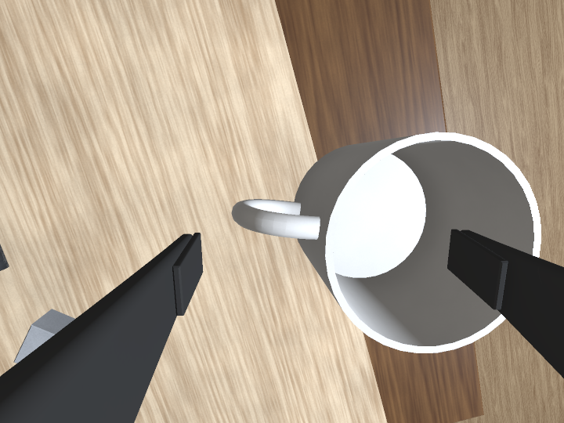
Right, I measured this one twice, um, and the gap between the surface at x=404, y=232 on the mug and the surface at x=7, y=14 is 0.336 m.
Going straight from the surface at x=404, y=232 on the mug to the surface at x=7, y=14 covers 0.336 m.
